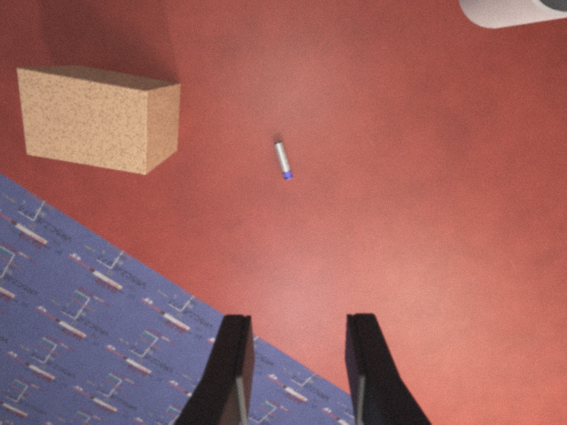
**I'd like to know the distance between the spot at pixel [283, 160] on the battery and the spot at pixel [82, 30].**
They're about 24.7 cm apart.

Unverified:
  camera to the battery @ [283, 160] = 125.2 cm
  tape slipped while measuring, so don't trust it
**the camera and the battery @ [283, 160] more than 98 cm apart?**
no

